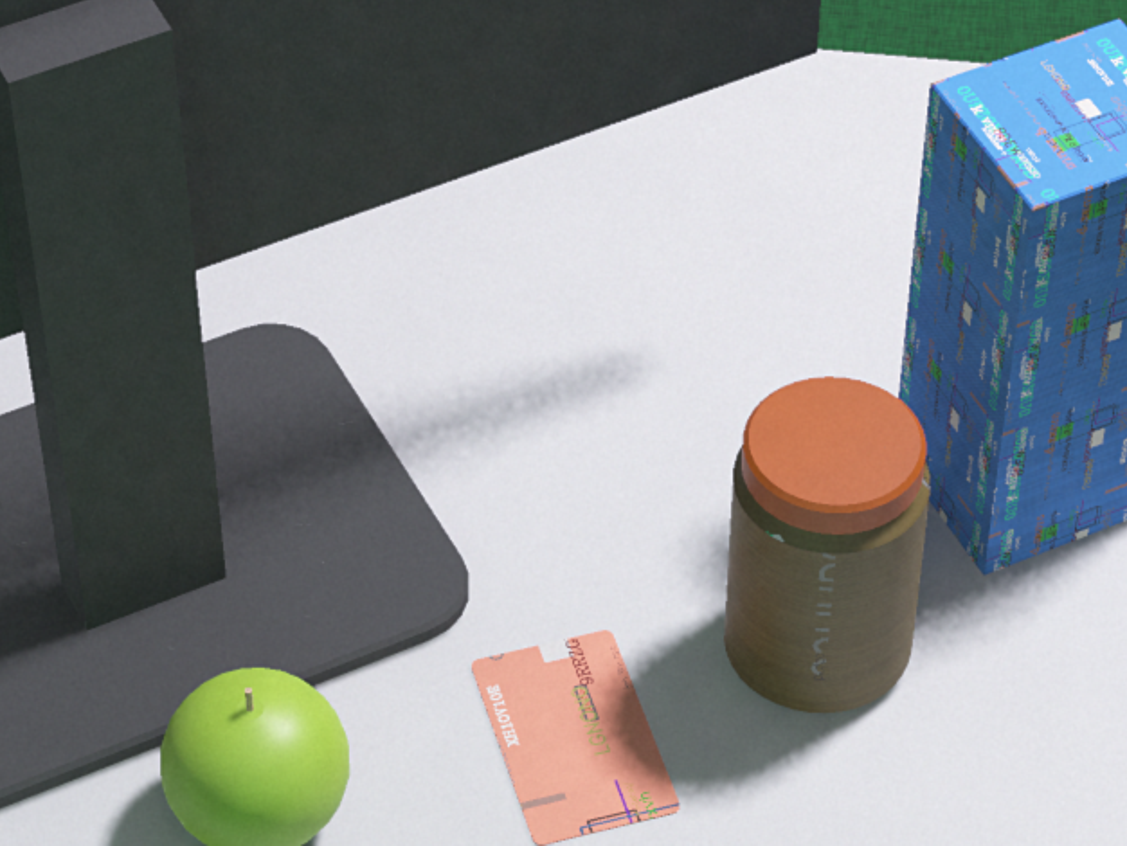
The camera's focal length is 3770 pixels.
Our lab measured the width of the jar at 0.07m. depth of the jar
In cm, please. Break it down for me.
Physical span = 7.0 cm, as given
Edges: (730, 538), (922, 551)
Span in pixels = √((922 − 730)² + (551 − 538)²) = 192 px
Distance from the camera = focal length × physical span ÷ span in pixels = 3770 × 7.0 ÷ 192 = 137.4 cm
